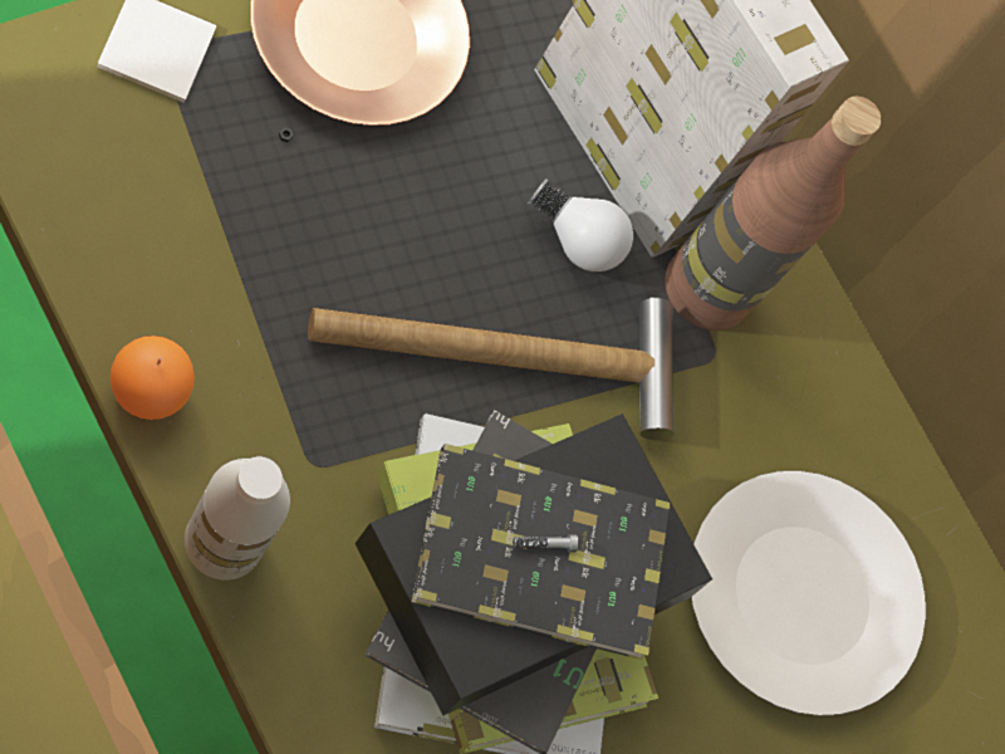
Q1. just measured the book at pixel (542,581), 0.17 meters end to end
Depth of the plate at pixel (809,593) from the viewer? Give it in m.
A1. 1.86 meters.

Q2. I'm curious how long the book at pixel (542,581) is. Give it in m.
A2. 0.17 meters.

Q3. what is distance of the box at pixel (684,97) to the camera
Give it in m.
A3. 1.8 meters.

